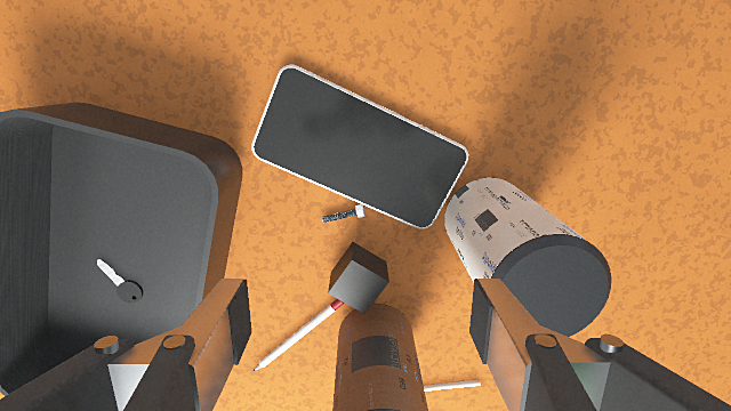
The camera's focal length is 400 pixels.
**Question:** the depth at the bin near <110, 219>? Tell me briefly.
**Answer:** Approximately 0.317 m.

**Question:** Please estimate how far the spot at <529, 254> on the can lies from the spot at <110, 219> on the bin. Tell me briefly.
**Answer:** My estimate is 0.31 m.

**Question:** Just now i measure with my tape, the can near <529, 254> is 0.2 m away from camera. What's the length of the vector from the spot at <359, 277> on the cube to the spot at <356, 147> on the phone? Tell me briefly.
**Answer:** 0.098 m

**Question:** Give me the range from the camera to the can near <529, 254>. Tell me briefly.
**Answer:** Using the given value, 0.2 m.

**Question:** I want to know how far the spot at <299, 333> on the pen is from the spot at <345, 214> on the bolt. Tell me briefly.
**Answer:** It comes to 0.12 m.

